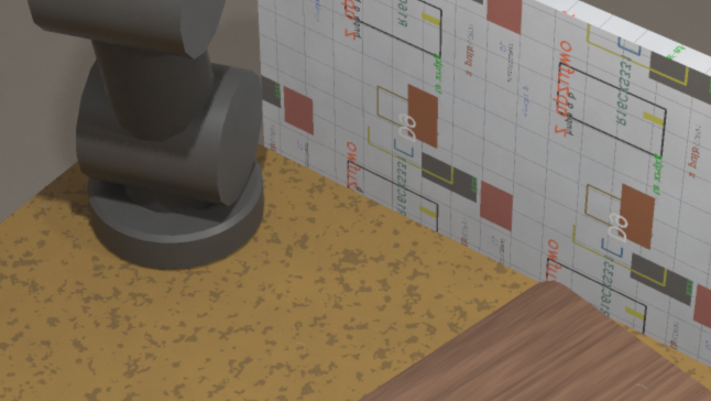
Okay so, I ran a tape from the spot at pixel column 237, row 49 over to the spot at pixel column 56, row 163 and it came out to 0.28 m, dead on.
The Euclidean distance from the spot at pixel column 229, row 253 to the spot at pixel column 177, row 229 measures 0.04 m.
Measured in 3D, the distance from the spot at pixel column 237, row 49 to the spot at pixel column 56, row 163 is 0.28 m.
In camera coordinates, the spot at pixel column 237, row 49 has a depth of 2.93 m.
